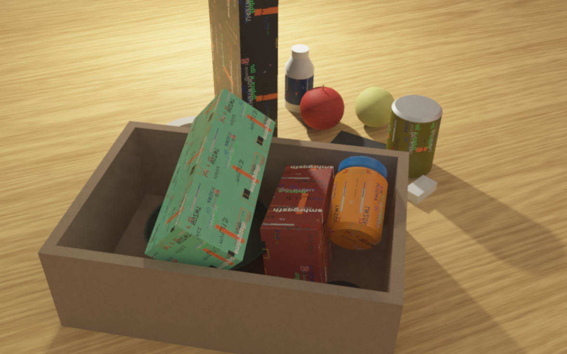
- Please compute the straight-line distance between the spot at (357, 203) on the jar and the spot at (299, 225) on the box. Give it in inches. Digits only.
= 3.1
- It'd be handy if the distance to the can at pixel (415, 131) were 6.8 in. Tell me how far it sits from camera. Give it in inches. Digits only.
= 35.3
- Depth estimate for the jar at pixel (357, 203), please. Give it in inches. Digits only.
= 27.9
